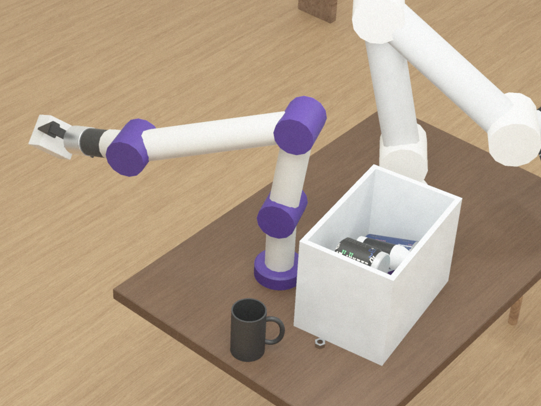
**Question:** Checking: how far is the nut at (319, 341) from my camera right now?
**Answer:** Depth: 2.47 m.

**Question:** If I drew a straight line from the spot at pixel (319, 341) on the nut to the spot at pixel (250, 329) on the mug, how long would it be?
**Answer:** 0.17 m

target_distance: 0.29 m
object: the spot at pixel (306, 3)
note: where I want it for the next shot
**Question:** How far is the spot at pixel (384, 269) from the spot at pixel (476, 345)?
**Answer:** 1.19 m or so.

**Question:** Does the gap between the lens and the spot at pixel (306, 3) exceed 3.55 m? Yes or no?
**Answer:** yes

